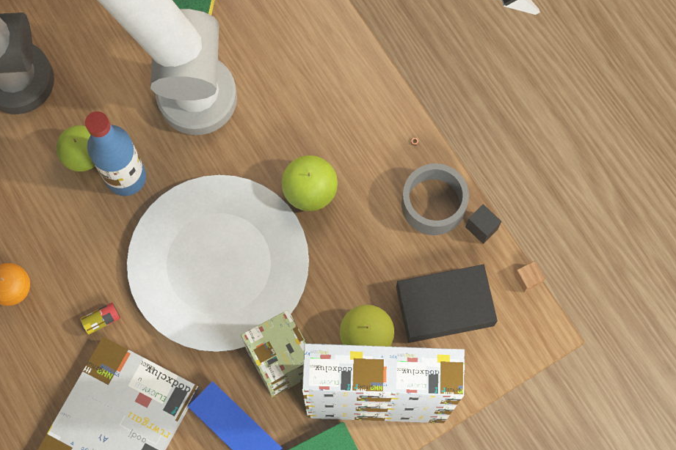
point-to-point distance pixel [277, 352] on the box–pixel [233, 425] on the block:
0.5 ft
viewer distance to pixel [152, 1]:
5 ft
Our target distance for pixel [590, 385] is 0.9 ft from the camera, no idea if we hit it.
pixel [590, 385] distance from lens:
8.6 ft
